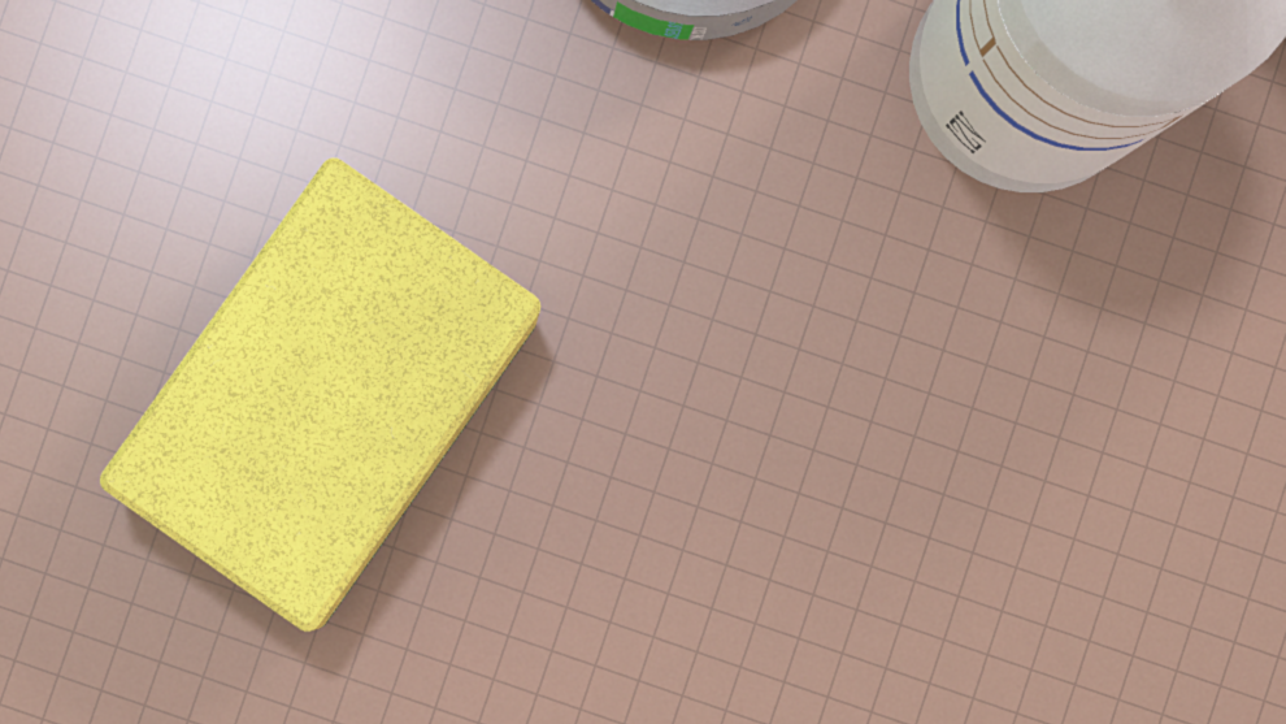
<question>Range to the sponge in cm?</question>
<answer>Approximately 59.5 centimeters</answer>
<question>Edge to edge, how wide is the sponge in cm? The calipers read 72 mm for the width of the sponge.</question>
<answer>7.2 centimeters</answer>
